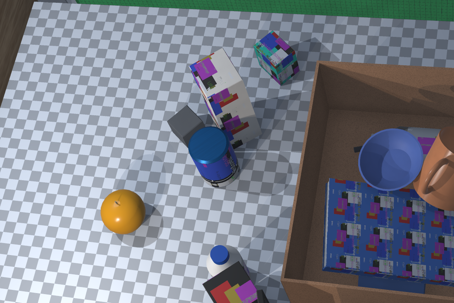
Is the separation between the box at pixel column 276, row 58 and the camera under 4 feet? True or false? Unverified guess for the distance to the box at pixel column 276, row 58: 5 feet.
false
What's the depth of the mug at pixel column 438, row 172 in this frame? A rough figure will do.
roughly 5 feet
